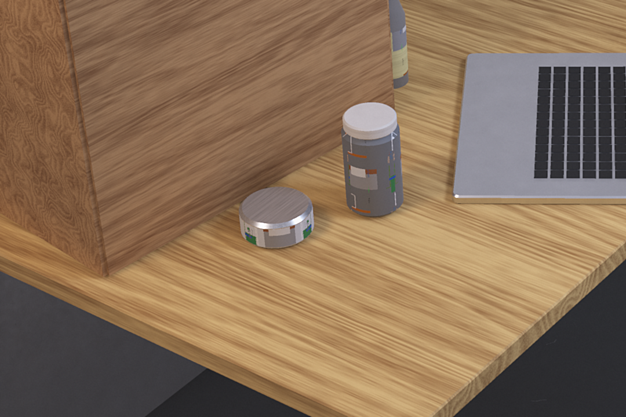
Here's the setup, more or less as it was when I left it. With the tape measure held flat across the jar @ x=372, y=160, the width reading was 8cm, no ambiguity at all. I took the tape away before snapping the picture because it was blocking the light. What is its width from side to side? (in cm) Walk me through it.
Real size = 8.0 cm (your figure)
There's nothing to calculate: the width is 8.0 cm.
